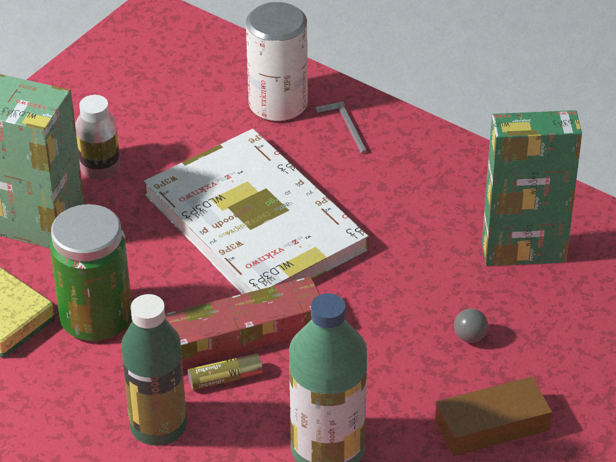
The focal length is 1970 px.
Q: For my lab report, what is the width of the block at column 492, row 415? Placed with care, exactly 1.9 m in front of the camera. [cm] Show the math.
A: Depth: about 190.0 cm (from the question)
Edges: (486, 388), (500, 443)
Size in pixels = sqrt((500 - 486)^2 + (443 - 388)^2) = 57 px
Real size = depth * size in pixels / focal length = 190.0 * 57 / 1970 = 5.5 cm
